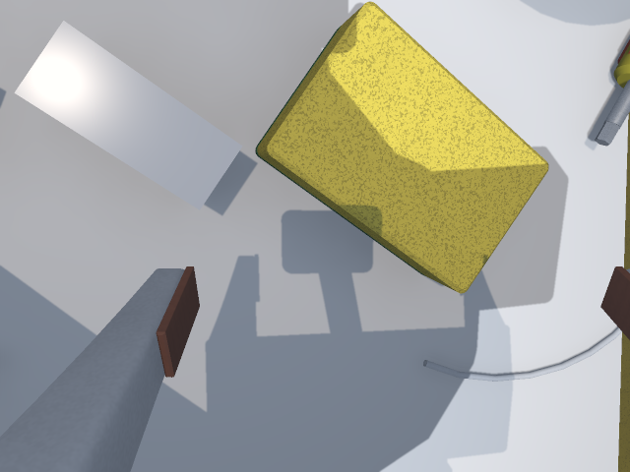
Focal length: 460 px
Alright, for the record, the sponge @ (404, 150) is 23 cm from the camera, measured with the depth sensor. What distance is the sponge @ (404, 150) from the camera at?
23 cm
